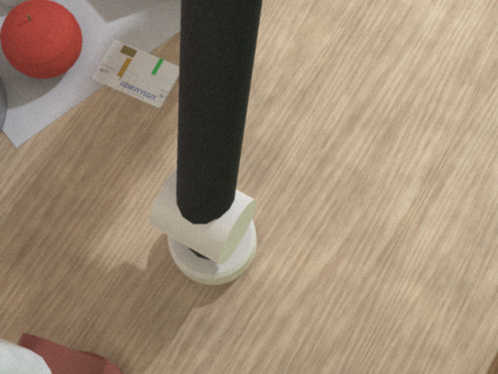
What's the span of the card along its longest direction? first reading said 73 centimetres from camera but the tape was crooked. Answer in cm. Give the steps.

Depth ≈ 88.0 cm
Endpoints: (103, 58), (170, 88)
Apparent size = √((170 − 103)² + (88 − 58)²) = 73 px
Focal length ≈ 800 px
True size = depth × apparent size / focal length = 88.0 × 73 / 800 = 8.0 cm
